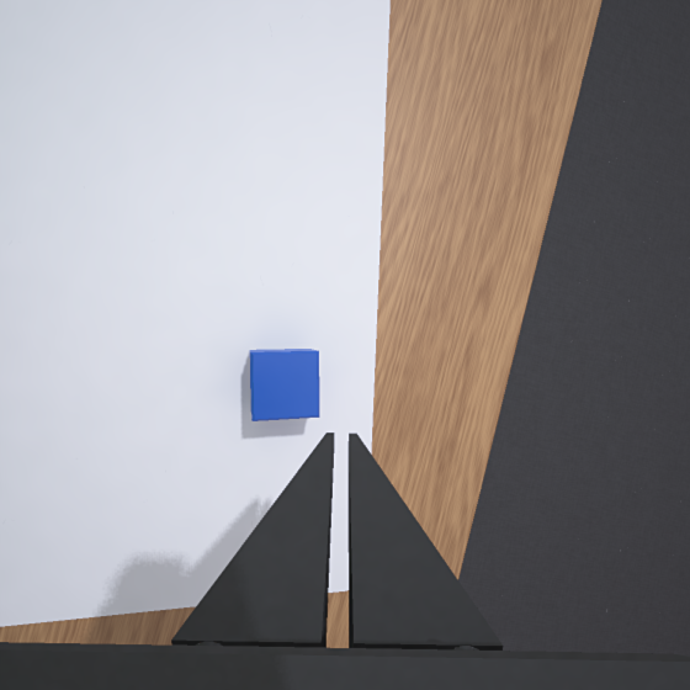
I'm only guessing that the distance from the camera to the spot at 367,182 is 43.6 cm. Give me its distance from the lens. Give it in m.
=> ~0.296 meters.
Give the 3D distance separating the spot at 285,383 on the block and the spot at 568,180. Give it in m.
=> ~1.264 meters.
